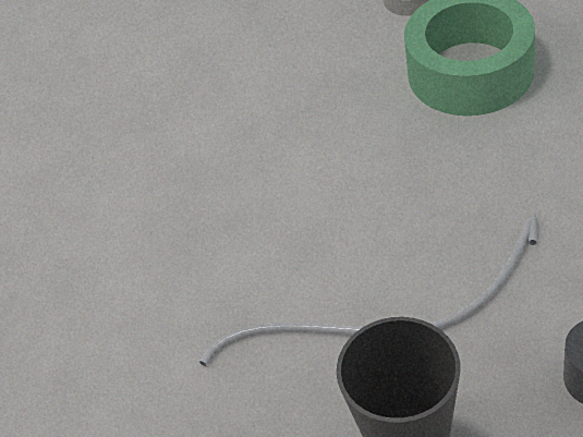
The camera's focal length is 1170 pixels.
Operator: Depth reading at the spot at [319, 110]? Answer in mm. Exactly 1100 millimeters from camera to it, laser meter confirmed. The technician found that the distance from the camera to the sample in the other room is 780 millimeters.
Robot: 1100 millimeters
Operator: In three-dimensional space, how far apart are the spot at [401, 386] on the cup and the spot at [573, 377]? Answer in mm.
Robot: 123 millimeters
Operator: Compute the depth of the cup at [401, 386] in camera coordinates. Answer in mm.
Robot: 861 millimeters
